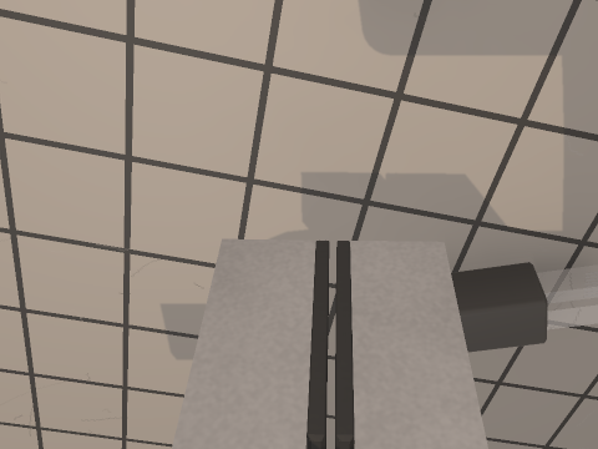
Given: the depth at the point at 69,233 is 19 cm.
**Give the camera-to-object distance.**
19 cm

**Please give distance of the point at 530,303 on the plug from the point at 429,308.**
8 cm

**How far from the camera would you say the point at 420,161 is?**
17 cm

